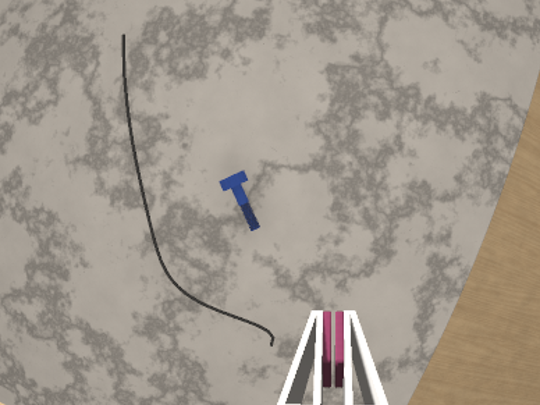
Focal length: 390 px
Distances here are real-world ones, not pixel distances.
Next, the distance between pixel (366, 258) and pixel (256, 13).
11.9 inches
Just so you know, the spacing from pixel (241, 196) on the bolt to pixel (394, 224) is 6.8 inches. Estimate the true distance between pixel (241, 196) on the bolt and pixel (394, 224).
6.8 inches
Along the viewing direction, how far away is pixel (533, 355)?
49.9 inches
